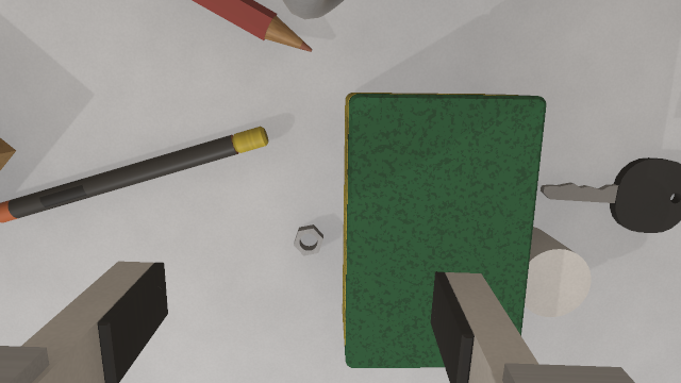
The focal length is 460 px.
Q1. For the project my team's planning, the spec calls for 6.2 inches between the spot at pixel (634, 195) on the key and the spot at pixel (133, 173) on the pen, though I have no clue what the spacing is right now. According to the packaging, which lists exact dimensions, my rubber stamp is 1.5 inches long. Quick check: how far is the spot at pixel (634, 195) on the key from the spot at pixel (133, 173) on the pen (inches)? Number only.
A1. 7

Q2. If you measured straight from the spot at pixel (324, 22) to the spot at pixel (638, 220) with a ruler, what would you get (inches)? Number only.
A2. 5.3

